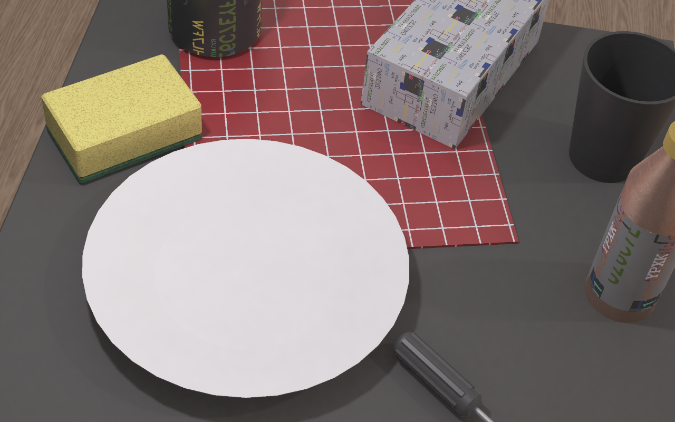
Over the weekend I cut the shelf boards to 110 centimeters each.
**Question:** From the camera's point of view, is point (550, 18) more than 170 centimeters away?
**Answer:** yes

